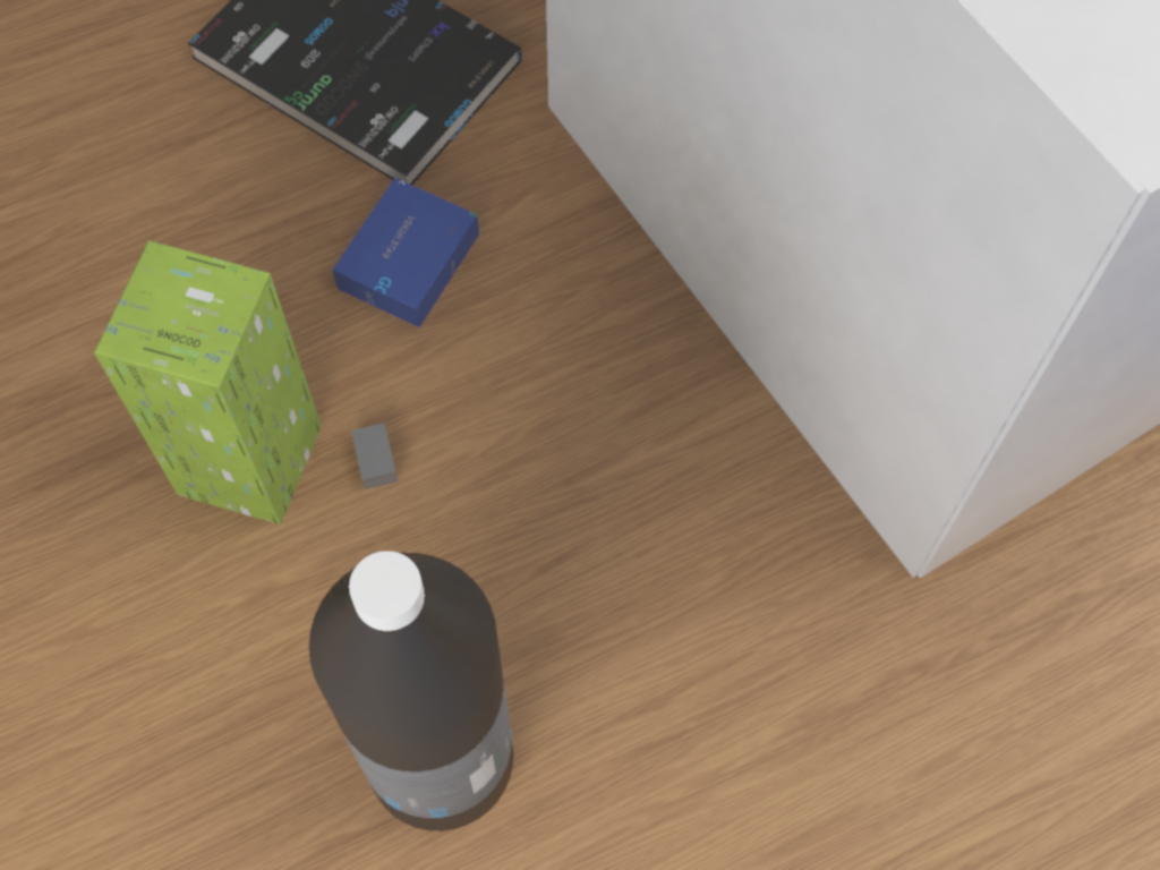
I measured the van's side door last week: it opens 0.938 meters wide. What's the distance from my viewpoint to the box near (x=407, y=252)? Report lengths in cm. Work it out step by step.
True span ≈ 7.0 cm
Endpoints: (364, 224), (450, 279)
Span in the image = √((450 − 364)² + (279 − 224)²) = 102 px
Focal length ≈ 1580 px
Distance from the camera = focal length × true span ÷ span in the image = 1580 × 7.0 ÷ 102 = 108.4 cm
